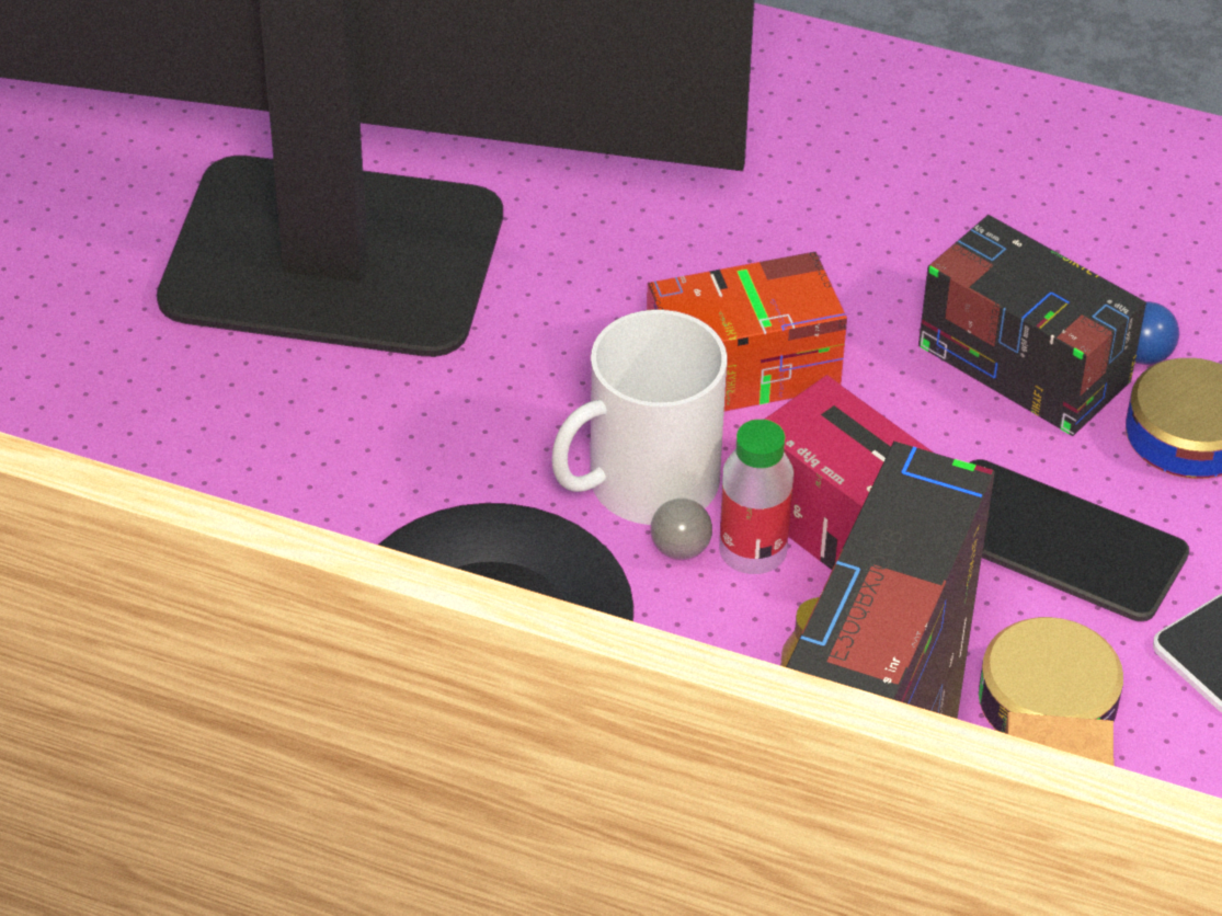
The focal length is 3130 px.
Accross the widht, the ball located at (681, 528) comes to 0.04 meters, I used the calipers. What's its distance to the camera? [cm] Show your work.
True size = 4.0 cm (from the question)
Edges: (650, 528), (711, 528)
Apparent size = 711 - 650 = 61 px
Depth = focal length * true size / apparent size = 3130 * 4.0 / 61 = 205.2 cm
